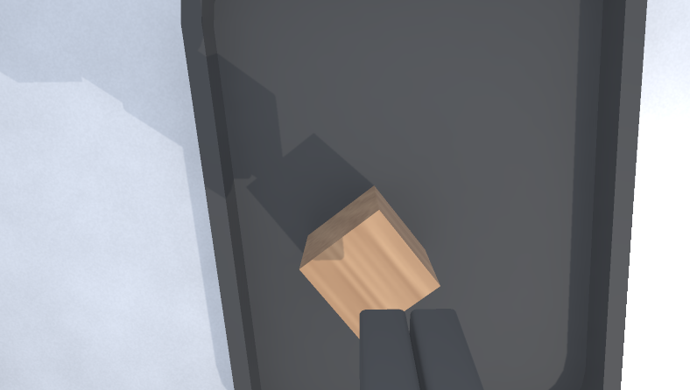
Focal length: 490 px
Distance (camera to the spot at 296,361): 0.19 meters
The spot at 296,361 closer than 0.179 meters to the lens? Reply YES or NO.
NO.
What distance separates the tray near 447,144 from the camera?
Depth: 0.169 meters.
